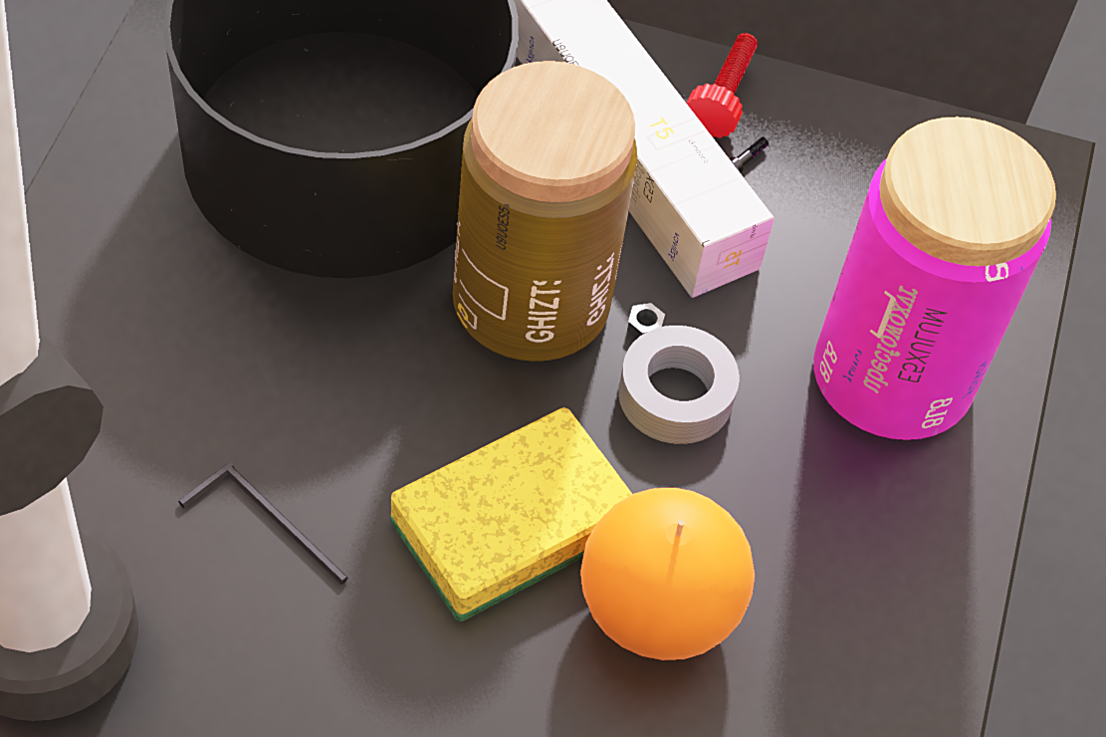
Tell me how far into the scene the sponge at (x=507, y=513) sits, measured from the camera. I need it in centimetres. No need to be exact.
about 91 centimetres
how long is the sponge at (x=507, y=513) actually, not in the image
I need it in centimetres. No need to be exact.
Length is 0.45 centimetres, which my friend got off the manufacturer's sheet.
It looks closer to 10 centimetres, so I'd double-check that 0.45 centimetres.
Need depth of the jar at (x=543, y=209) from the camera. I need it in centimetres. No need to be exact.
about 88 centimetres
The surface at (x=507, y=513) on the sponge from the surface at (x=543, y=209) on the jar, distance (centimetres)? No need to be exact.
about 14 centimetres
